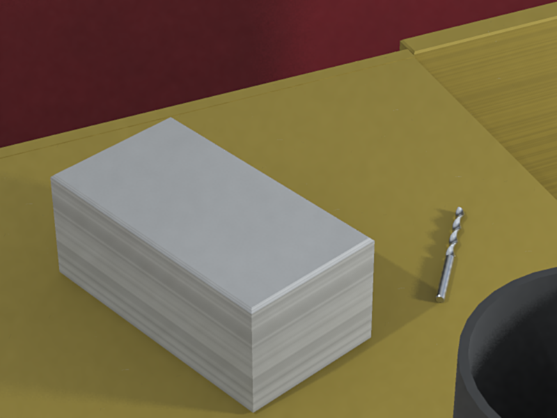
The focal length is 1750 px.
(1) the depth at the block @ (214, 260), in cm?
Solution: roughly 62.3cm
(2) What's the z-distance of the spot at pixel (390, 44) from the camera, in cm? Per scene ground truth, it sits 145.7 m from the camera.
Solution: I think there's been a mix-up: it looks like 145.7cm, not 145.7 m.
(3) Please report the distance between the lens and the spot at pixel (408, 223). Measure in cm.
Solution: roughly 72.2cm
